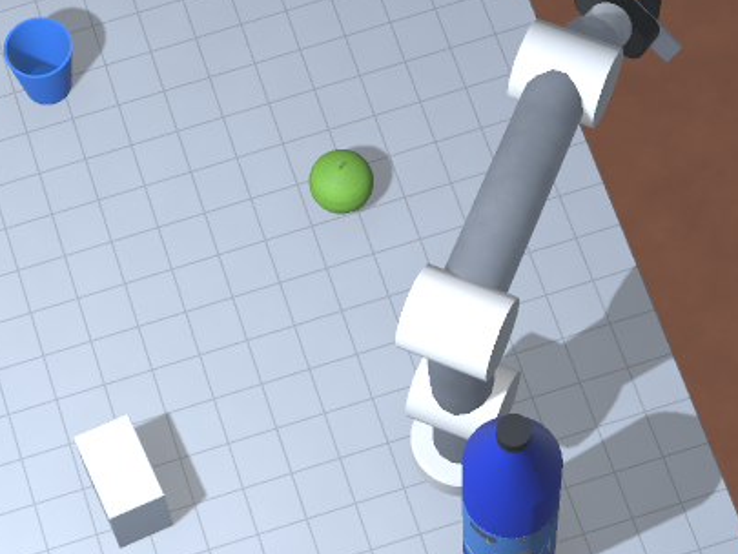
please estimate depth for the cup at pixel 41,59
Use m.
2.83 m

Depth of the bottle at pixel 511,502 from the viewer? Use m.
2.38 m

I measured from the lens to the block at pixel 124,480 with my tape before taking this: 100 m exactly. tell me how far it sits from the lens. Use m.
About 2.56 m, going by the photo. Is 100 m a typo?

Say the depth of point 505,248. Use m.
2.36 m

